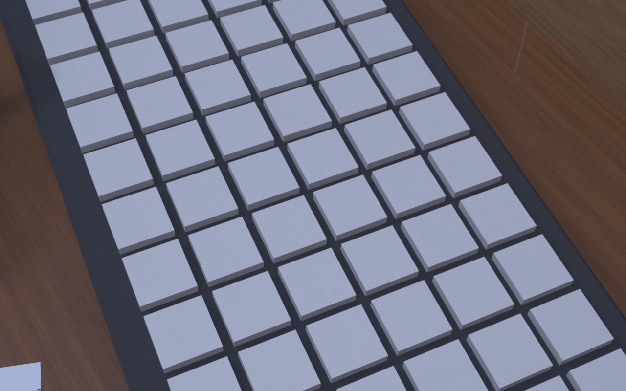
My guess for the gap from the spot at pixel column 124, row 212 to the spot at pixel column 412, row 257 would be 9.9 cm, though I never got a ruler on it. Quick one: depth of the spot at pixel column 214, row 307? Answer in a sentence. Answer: The spot at pixel column 214, row 307 has a depth from the camera of 23.5 cm.
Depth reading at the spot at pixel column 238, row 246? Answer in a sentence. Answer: The camera is separated from the spot at pixel column 238, row 246 by 24.2 cm.
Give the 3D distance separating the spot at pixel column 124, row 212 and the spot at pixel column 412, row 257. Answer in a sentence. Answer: From the spot at pixel column 124, row 212 to the spot at pixel column 412, row 257 it is 8.2 cm.
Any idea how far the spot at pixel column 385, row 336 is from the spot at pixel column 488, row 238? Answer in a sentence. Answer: Between the spot at pixel column 385, row 336 and the spot at pixel column 488, row 238, the distance is 4.2 cm.
